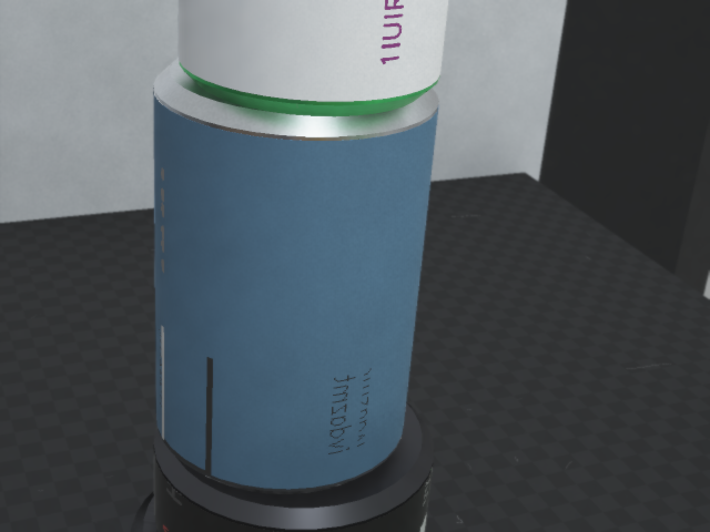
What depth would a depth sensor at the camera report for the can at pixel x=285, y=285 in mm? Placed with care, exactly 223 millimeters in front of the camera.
223 millimeters
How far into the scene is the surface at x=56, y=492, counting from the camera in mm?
335 millimeters
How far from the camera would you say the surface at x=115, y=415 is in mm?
374 millimeters
